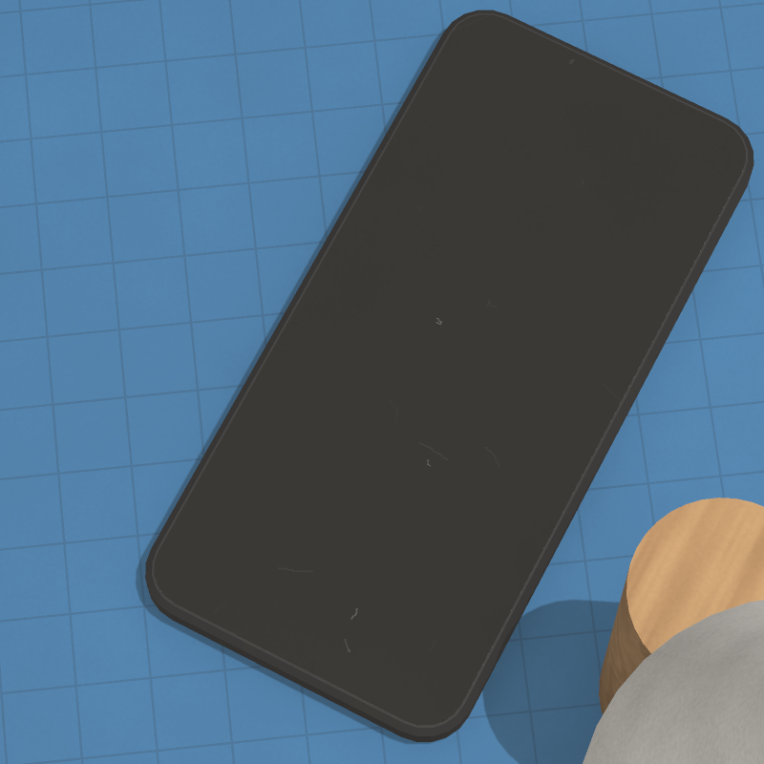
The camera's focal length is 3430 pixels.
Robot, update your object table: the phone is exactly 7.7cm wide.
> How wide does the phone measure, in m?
0.077 m
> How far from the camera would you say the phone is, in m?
0.752 m
